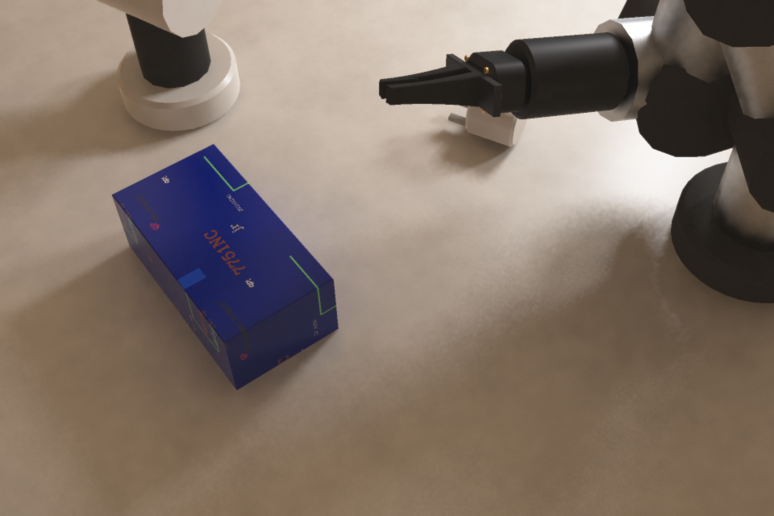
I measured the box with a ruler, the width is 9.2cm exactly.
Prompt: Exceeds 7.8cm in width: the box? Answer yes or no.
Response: Yes

